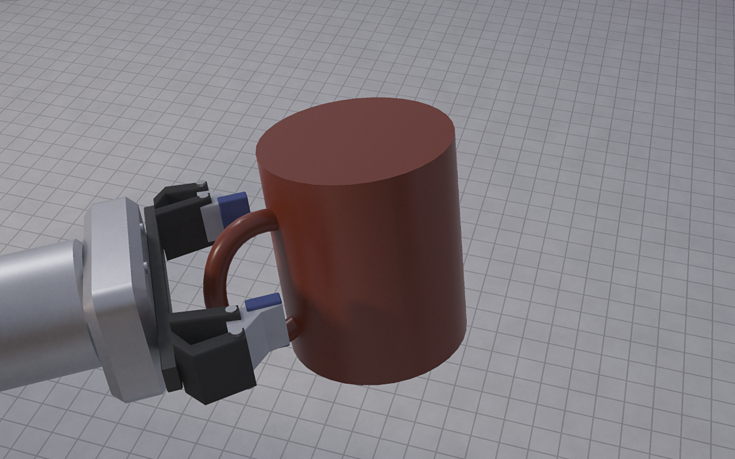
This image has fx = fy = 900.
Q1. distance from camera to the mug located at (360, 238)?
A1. 36 cm

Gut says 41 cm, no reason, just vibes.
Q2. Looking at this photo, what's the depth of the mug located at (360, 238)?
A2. 36 cm

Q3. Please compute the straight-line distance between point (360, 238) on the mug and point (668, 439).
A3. 133.4 cm

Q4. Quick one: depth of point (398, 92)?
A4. 234.2 cm

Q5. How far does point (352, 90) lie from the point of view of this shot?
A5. 234.8 cm

